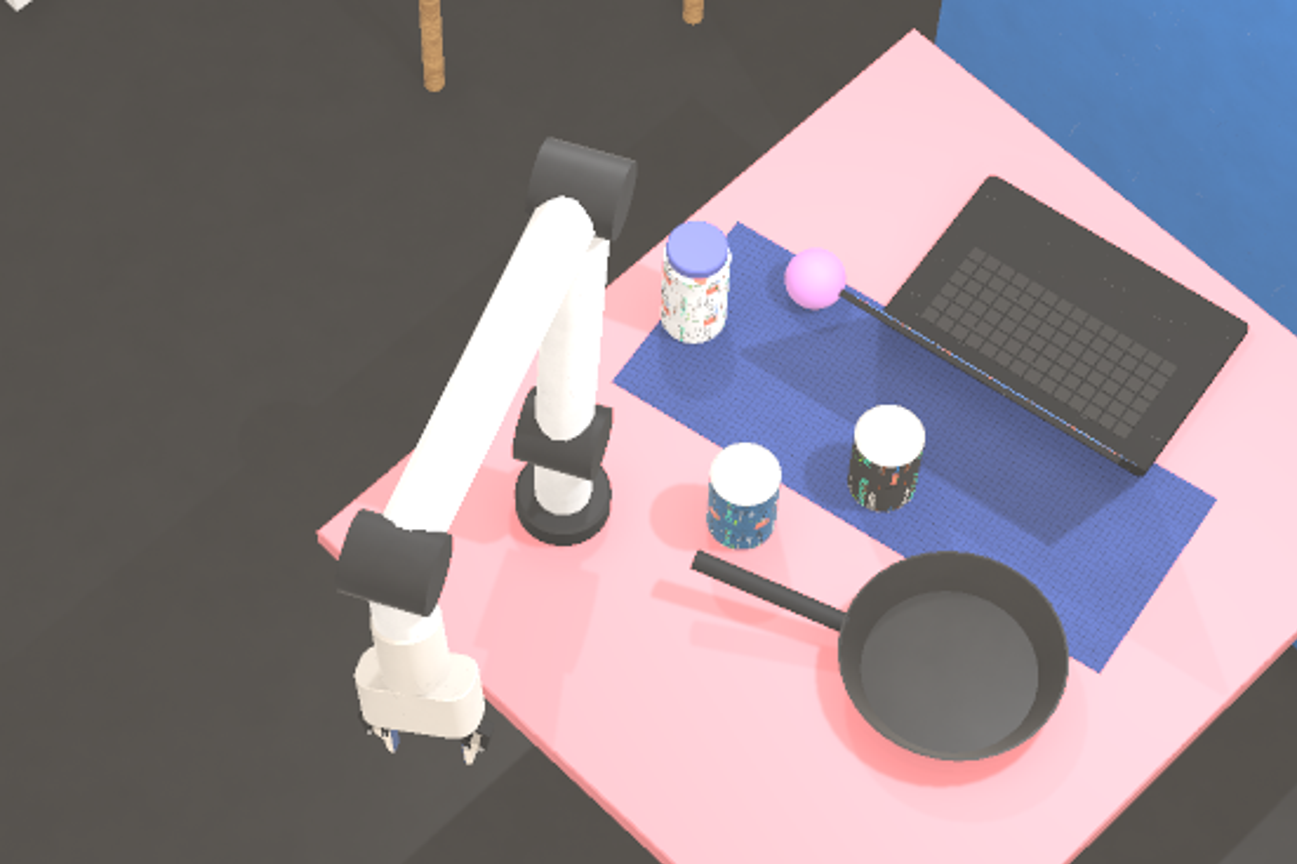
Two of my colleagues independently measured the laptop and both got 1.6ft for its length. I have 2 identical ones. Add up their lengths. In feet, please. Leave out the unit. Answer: 3.2
